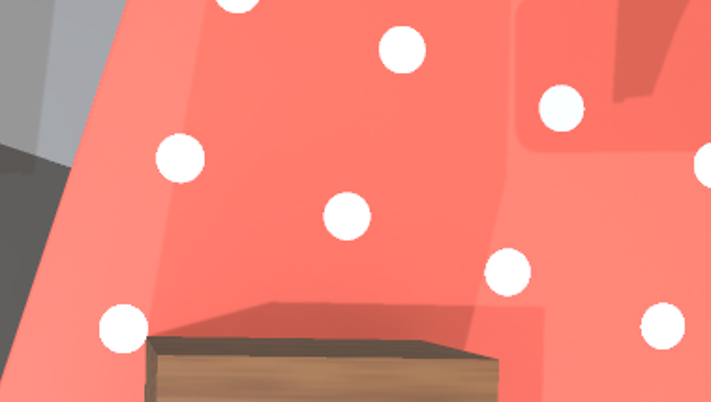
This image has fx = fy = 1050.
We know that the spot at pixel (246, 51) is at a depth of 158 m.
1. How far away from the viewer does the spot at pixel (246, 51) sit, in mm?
158 m can't be right. It looks like about 158 millimetres.
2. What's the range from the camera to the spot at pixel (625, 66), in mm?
173 millimetres.
